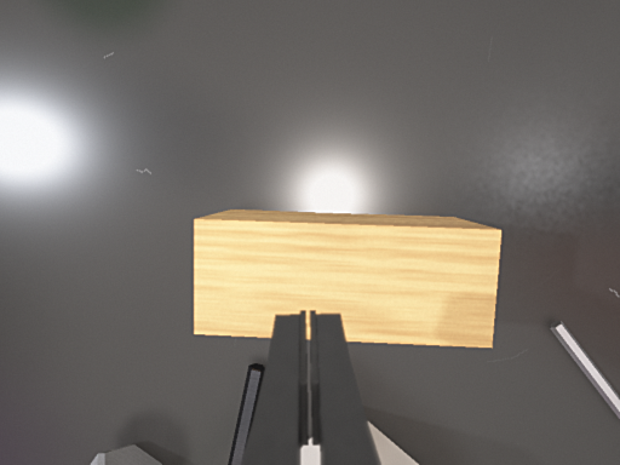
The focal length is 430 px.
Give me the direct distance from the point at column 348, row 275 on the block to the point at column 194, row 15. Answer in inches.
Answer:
5 in.
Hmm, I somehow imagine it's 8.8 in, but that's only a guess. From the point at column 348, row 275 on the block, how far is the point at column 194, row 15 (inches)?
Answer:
5 in.
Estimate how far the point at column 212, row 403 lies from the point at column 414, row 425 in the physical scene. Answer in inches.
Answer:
3.6 in.
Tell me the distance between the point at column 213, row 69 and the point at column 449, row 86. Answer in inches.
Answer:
3.8 in.
